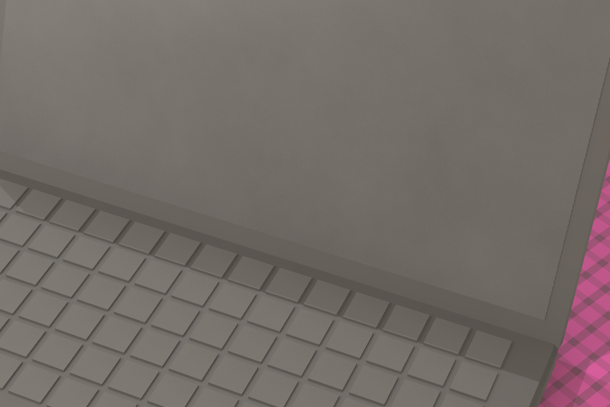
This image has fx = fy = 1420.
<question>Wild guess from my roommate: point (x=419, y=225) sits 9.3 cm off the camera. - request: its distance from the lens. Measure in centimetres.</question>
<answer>62.5 cm or so.</answer>
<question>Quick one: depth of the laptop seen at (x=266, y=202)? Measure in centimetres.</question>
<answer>I'd estimate 65.1 cm.</answer>
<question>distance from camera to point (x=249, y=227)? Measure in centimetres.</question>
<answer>It's about 65.7 cm away.</answer>
